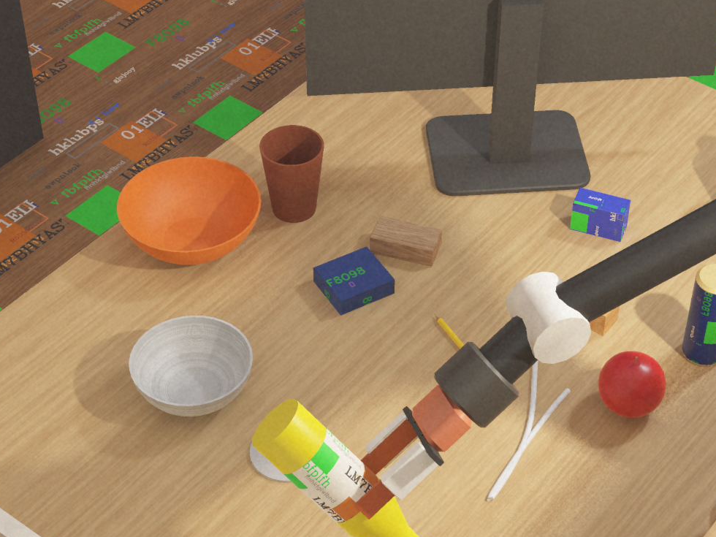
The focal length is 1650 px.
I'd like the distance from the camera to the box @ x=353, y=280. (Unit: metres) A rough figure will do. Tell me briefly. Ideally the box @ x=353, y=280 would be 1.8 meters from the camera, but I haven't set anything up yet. The z-distance from the camera to the box @ x=353, y=280 is 2.1 meters.
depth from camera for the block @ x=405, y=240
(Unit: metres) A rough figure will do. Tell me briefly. The depth of the block @ x=405, y=240 is 2.2 meters.
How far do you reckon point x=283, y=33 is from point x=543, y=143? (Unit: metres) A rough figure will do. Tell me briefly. Measured in 3D, the distance from point x=283, y=33 to point x=543, y=143 is 1.5 meters.
